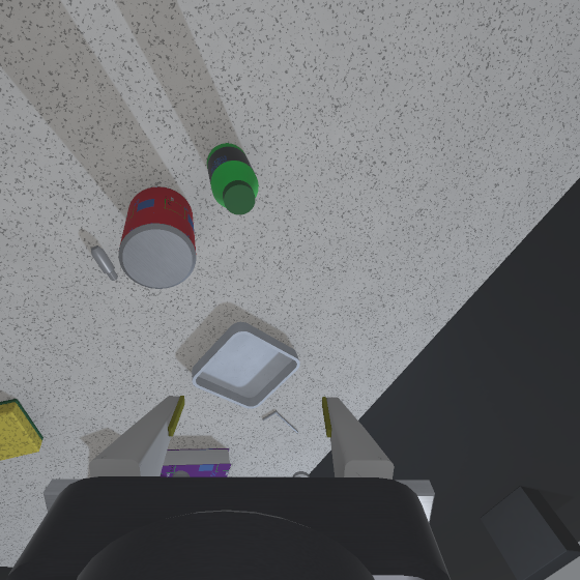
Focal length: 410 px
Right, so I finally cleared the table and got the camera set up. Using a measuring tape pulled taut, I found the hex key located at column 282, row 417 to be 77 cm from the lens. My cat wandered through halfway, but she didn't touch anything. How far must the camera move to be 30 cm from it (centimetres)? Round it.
47 cm

